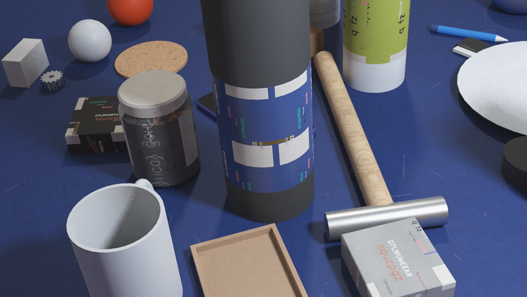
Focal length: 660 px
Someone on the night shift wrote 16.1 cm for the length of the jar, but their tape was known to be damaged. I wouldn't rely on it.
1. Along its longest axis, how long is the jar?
11.9 cm
